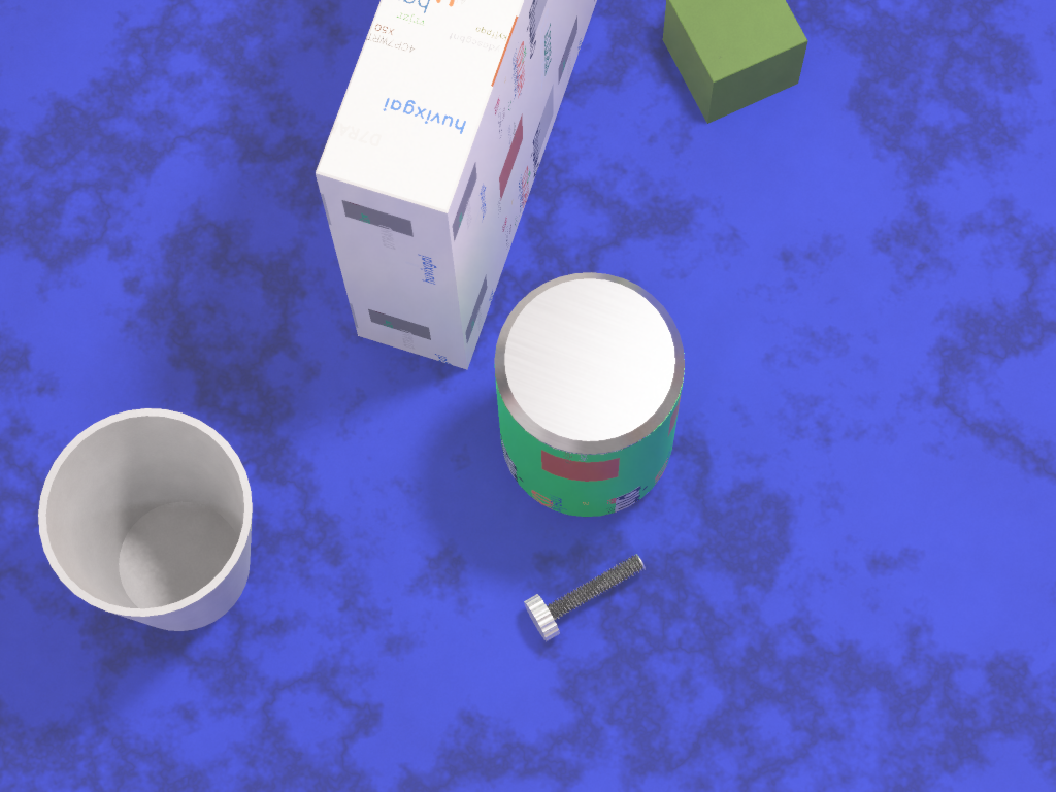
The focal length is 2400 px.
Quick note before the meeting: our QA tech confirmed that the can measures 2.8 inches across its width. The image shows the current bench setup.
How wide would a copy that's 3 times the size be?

8.4 inches

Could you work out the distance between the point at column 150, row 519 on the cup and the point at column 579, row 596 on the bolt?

7.3 inches

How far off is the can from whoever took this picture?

36.6 inches

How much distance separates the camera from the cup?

40.4 inches

